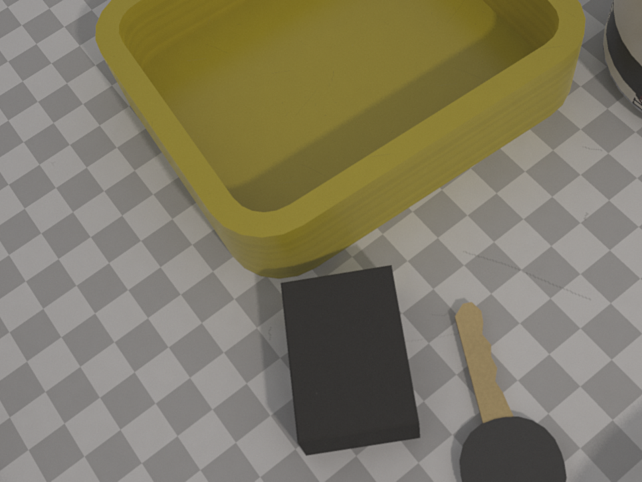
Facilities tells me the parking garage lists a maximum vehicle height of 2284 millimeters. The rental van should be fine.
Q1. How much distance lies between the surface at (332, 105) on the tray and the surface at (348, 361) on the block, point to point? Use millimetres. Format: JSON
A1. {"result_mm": 86}

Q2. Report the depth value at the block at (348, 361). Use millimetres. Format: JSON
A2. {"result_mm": 196}

